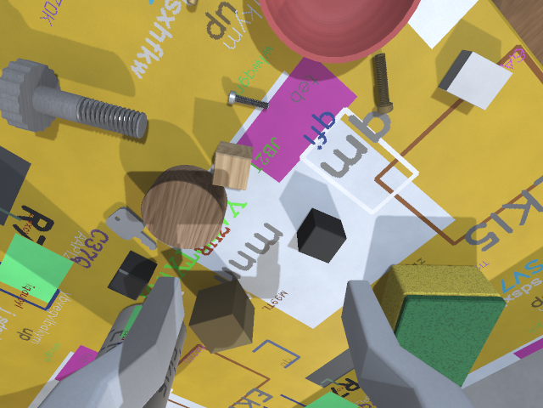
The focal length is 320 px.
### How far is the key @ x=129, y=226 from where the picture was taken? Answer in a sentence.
That's 24.6 centimetres.

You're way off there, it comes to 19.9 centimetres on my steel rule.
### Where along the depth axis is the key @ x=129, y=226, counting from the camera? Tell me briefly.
According to the information above, 19.9 centimetres.

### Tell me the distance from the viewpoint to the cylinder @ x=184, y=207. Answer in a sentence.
It's 17.1 centimetres away.

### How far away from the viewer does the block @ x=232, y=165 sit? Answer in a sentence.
The depth is 16.1 centimetres.

